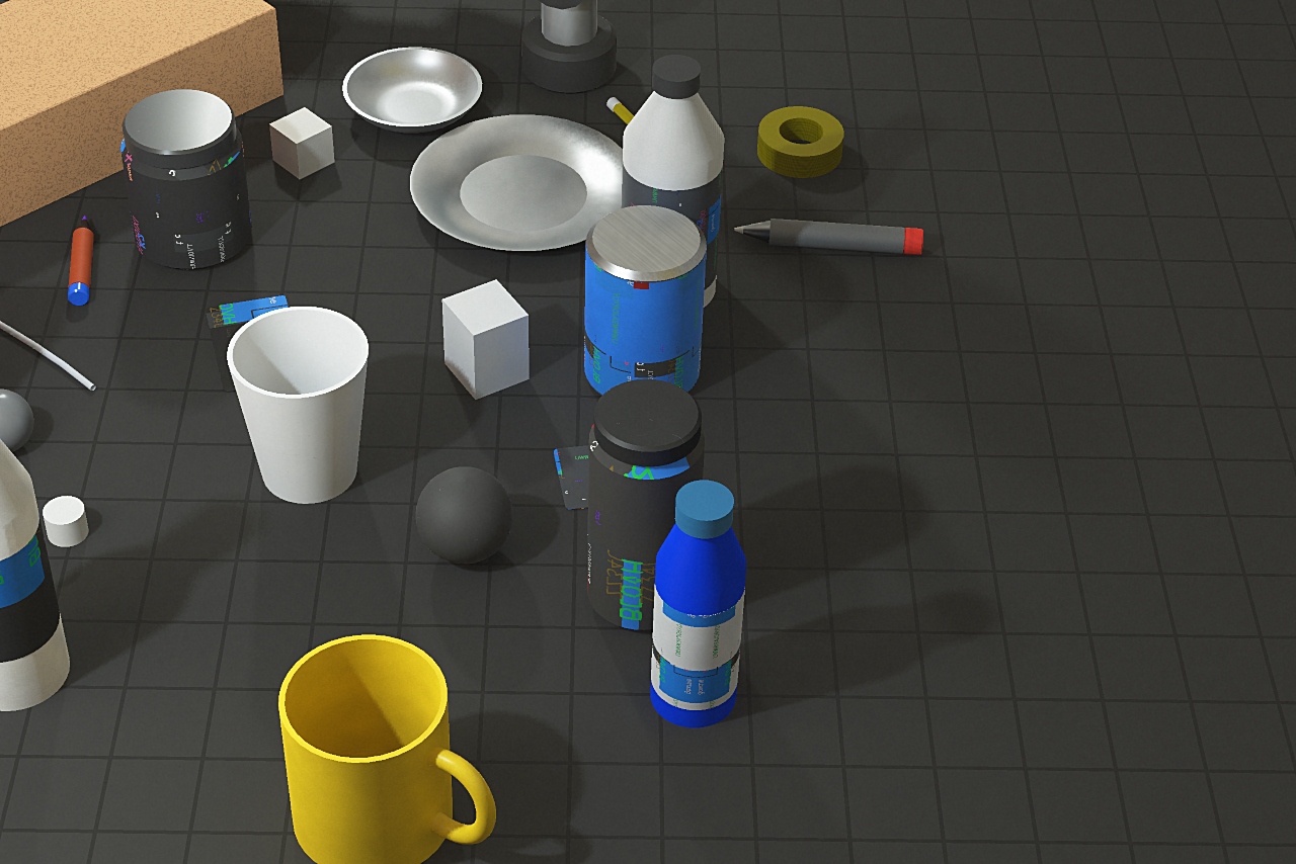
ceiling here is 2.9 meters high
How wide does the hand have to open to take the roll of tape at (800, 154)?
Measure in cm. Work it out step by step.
Depth ≈ 167.0 cm
Edges: (759, 138), (841, 145)
Span in the image = √((841 − 759)² + (145 − 138)²) = 82 px
Focal length ≈ 2350 px
Physical span = depth × span in the image / focal length = 167.0 × 82 / 2350 = 5.8 cm
